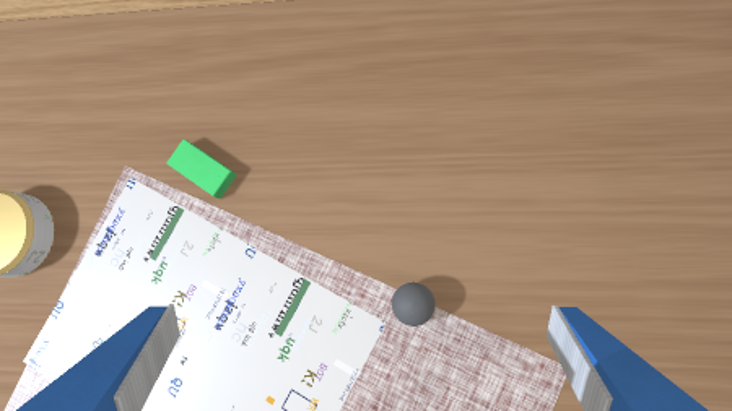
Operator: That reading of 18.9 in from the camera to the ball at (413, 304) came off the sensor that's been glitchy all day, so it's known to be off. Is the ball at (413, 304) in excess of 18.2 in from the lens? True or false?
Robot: False
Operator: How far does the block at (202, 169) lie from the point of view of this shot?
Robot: 18.4 in
